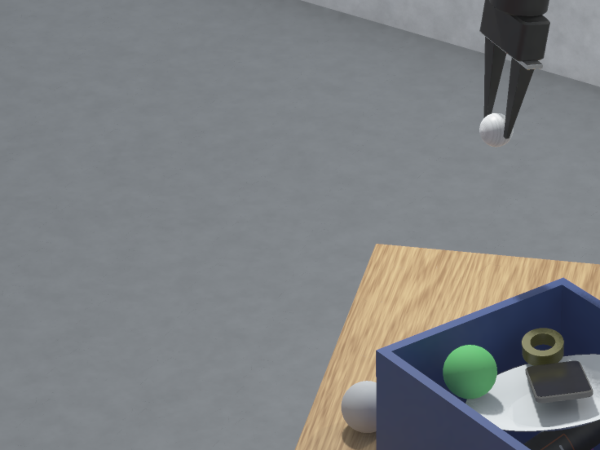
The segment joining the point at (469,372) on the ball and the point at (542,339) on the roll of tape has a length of 0.16 m.
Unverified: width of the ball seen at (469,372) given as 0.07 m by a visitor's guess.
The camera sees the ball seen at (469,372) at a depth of 3.16 m.
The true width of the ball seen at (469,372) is 0.06 m.
